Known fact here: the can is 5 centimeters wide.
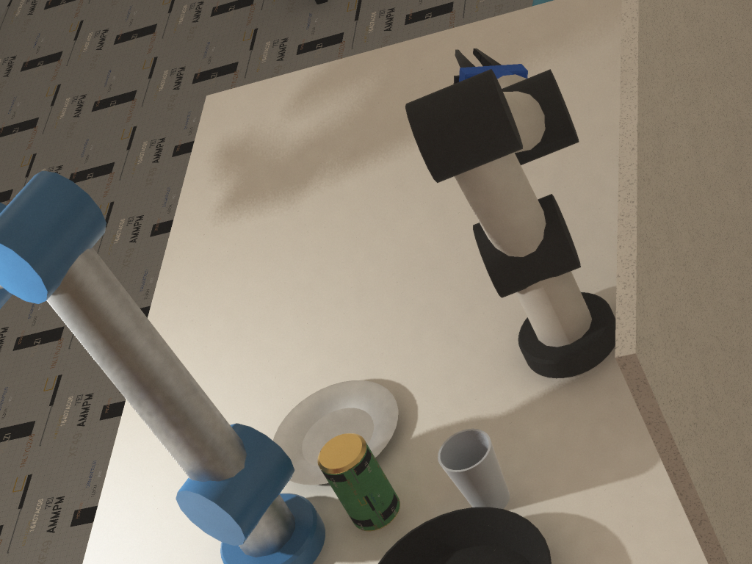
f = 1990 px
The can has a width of 5 centimeters.
